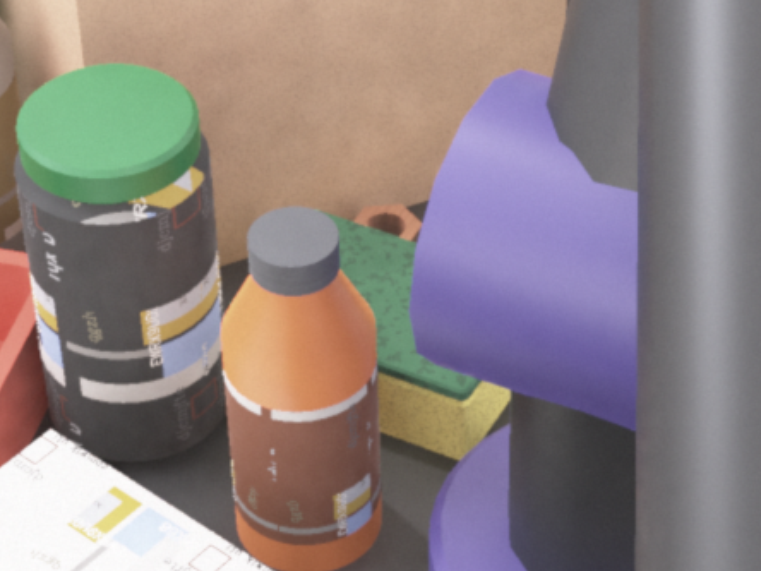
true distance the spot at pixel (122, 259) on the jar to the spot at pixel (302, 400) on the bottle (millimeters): 82
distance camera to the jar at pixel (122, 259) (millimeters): 907
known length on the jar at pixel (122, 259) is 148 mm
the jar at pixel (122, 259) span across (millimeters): 66
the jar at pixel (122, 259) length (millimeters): 148
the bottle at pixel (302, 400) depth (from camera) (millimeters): 885
